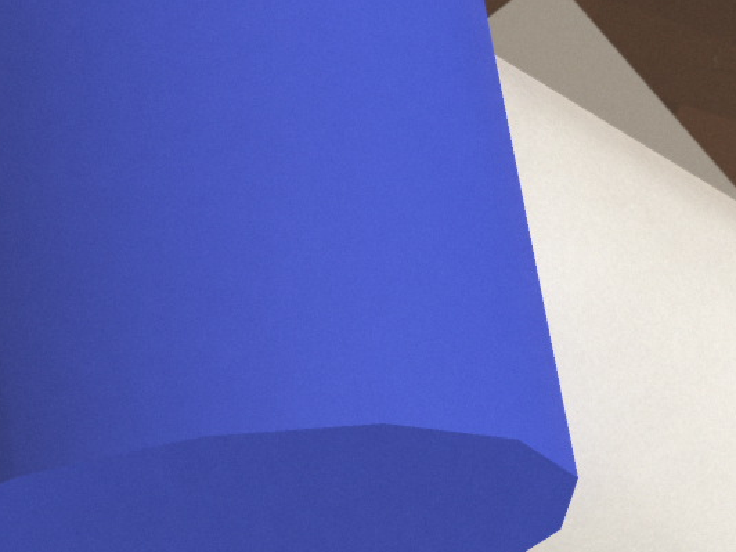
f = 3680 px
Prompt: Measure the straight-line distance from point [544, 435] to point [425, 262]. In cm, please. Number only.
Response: 2.5

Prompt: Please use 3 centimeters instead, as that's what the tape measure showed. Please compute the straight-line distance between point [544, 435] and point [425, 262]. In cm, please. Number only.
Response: 3

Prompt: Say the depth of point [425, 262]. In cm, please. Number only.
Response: 47.8

